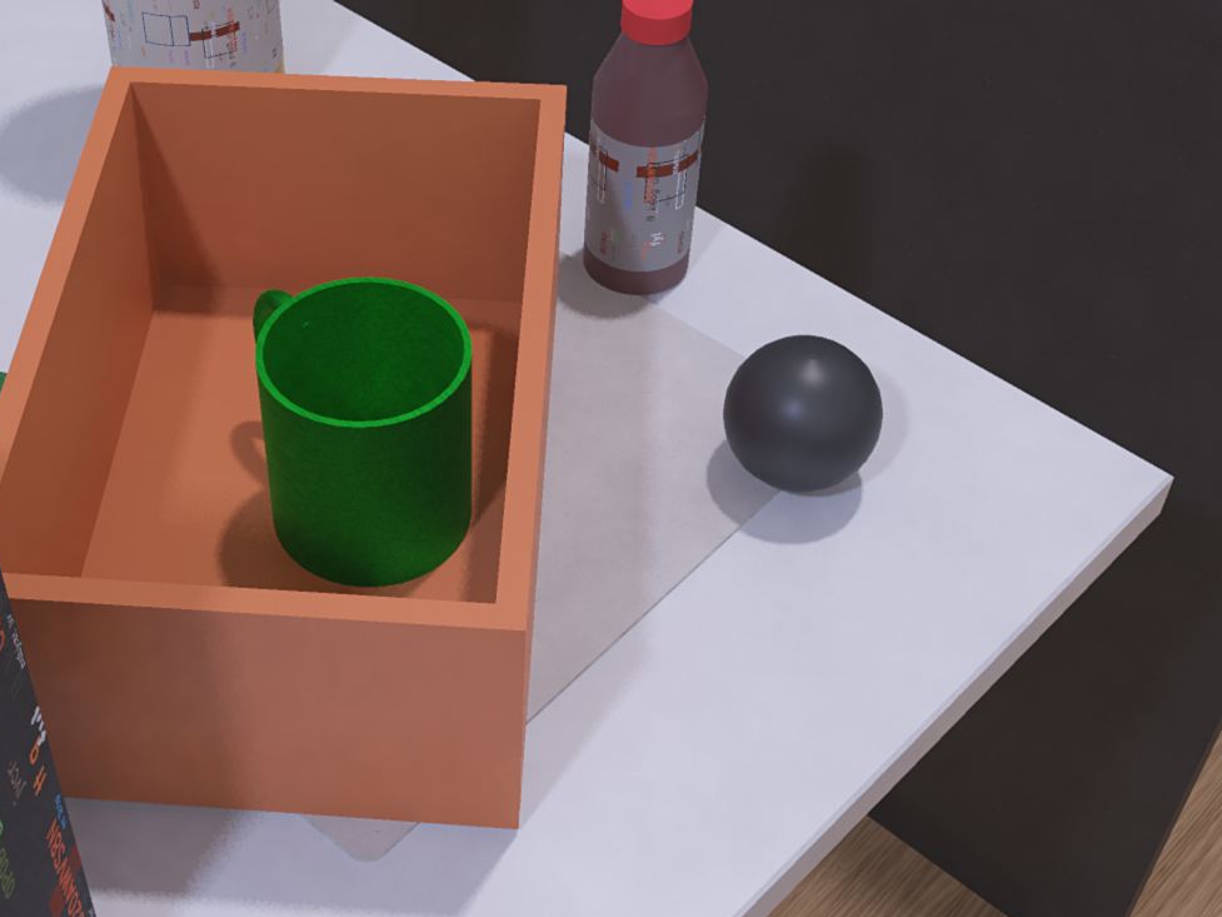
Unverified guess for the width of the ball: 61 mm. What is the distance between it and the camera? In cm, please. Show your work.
Actual size ≈ 6.5 cm
Edges: (723, 413), (882, 413)
Size in the image = 882 - 723 = 159 px
Focal length ≈ 1950 px
Distance from the camera = focal length × actual size / size in the image = 1950 × 6.5 / 159 = 79.7 cm
